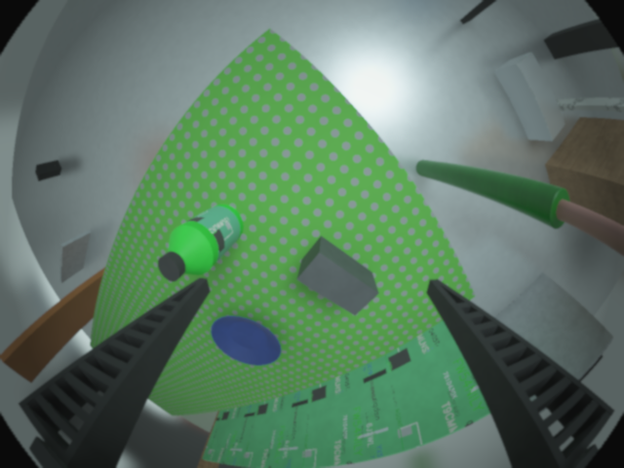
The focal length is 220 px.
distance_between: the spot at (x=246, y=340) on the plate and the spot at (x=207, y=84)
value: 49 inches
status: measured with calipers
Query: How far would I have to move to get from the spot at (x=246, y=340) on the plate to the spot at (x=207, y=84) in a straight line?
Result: 49 inches
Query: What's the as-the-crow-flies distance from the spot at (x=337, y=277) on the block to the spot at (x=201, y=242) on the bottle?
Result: Roughly 6.9 inches
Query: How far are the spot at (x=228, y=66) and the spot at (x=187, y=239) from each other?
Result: Roughly 10.1 inches
